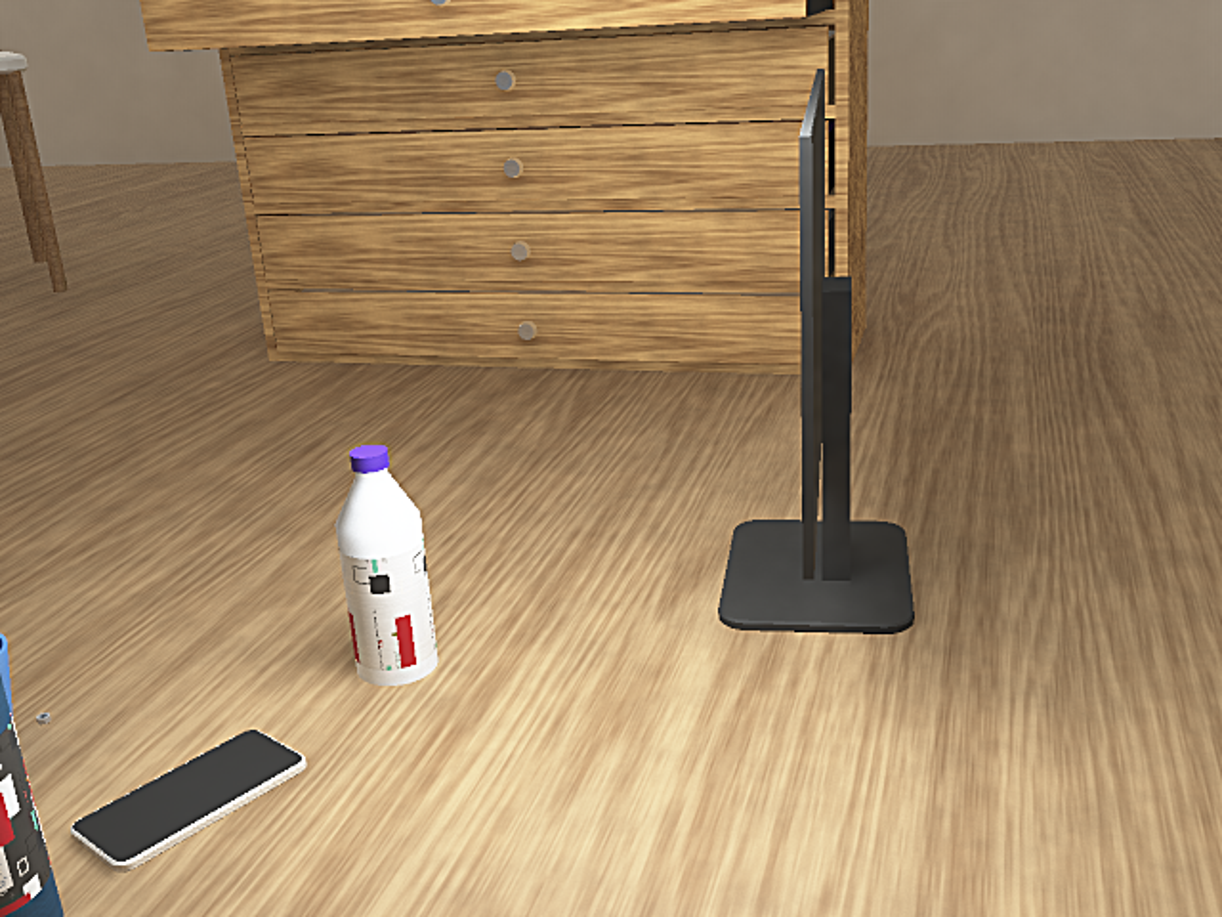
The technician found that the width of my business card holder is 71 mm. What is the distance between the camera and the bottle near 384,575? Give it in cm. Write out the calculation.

Real size ≈ 6.7 cm
Edges: (342, 571), (425, 559)
Size in pixels = √((425 − 342)² + (571 − 559)²) = 84 px
Focal length ≈ 1280 px
Distance from the camera = focal length × real size ÷ size in pixels = 1280 × 6.7 ÷ 84 = 102.1 cm
